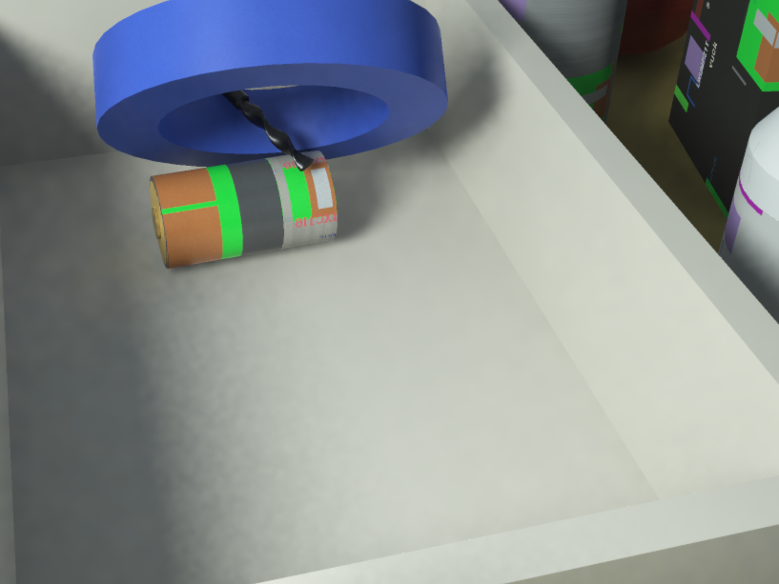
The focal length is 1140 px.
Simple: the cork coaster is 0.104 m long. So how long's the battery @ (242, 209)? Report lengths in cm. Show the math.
Distance ≈ 39.3 cm
Edge pixels: (154, 223), (334, 193)
Span in the image = √((334 − 154)² + (223 − 193)²) = 182 px
Actual span = distance × span in the image ÷ focal length = 39.3 × 182 ÷ 1140 = 6.3 cm
